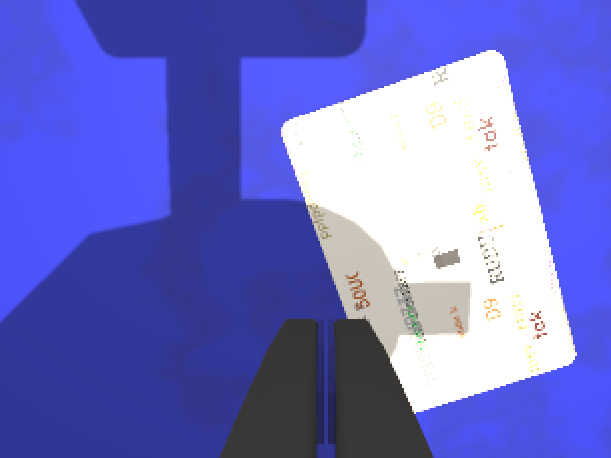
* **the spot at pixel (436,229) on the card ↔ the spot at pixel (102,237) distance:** 8.3 centimetres
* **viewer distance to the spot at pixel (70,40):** 13.1 centimetres
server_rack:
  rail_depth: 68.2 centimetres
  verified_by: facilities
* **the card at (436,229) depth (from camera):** 14.3 centimetres
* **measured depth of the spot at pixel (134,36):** 13 centimetres
